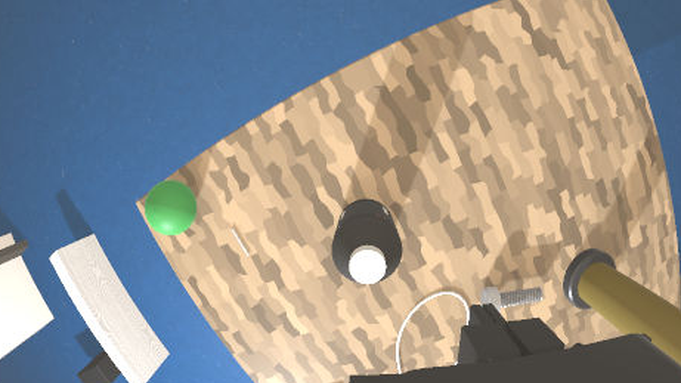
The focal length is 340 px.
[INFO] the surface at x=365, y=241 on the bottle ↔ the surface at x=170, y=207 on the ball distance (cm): 22.4
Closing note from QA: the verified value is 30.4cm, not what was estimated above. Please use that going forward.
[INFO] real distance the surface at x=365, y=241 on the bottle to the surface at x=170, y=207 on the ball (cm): 30.4
